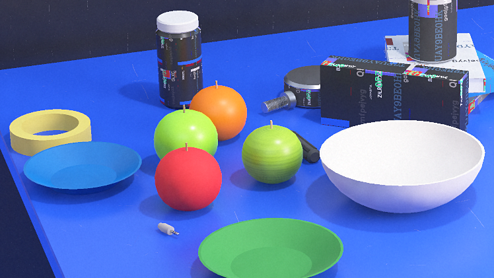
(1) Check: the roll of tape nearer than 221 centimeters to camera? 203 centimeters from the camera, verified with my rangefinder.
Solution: Yes.
